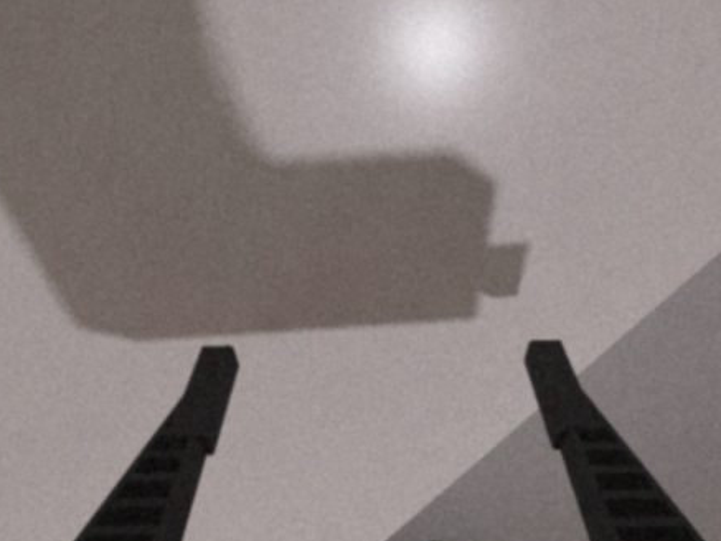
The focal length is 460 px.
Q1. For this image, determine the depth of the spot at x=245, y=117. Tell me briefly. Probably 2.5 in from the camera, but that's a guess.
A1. 5 in.

